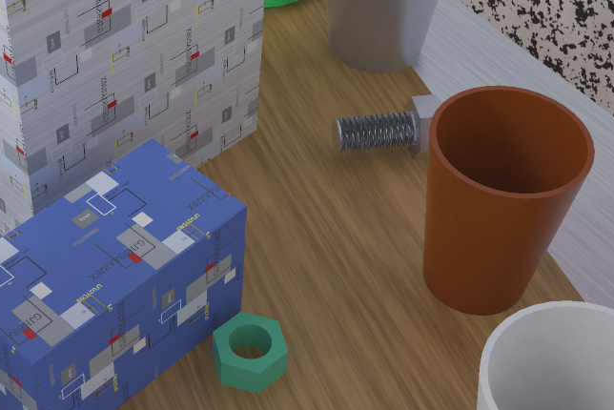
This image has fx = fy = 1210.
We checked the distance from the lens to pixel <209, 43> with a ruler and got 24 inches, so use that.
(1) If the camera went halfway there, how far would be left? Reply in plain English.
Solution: Going by the figure you gave, it's 12 inches.
